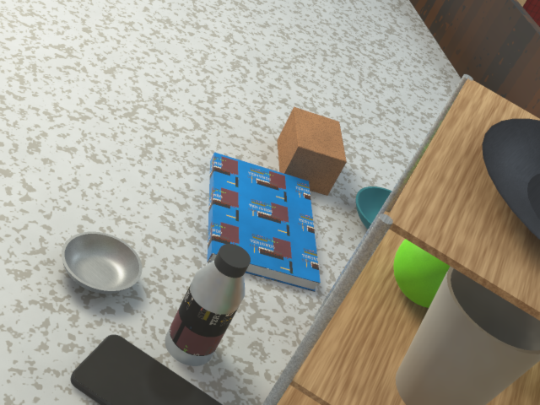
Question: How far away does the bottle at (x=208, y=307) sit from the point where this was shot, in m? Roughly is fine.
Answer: 0.78 m.

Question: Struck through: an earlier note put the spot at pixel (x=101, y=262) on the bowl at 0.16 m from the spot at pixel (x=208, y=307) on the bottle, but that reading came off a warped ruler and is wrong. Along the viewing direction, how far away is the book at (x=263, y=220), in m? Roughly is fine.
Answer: 1.02 m.

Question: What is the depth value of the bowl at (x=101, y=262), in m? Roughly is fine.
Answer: 0.88 m.

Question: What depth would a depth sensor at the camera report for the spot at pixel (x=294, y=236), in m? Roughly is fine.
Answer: 1.02 m.

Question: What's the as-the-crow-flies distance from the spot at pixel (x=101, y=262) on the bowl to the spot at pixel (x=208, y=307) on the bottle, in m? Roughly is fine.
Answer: 0.15 m.

